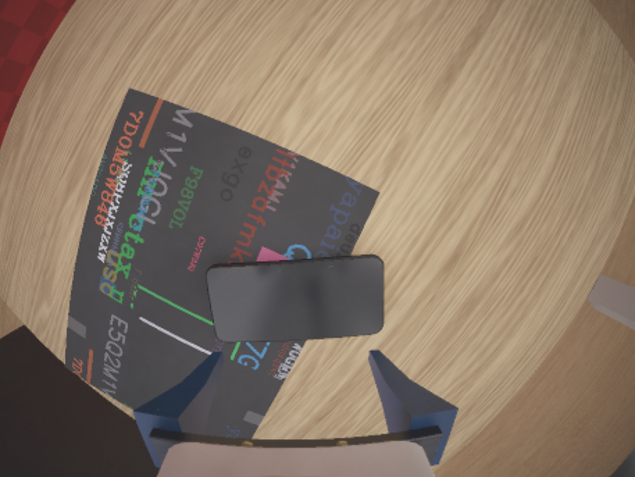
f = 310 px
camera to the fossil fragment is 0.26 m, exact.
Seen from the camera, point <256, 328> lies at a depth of 0.267 m.
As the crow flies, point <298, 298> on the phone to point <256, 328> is 0.048 m.
